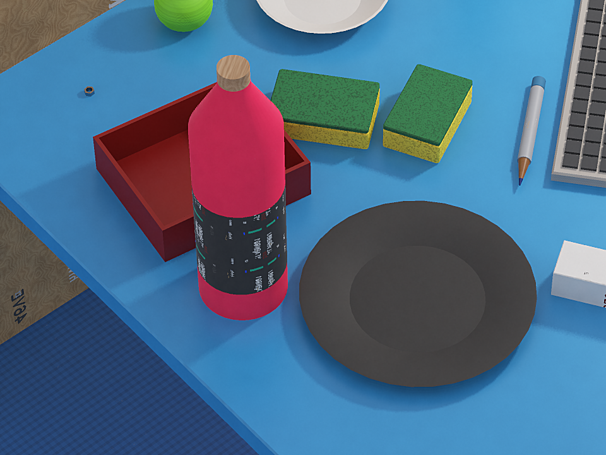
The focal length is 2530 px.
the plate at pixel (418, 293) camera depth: 2.48 m
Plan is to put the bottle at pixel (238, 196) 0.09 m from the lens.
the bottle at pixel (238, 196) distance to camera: 2.33 m
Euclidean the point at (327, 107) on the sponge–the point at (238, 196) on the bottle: 0.31 m
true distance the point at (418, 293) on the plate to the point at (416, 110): 0.22 m
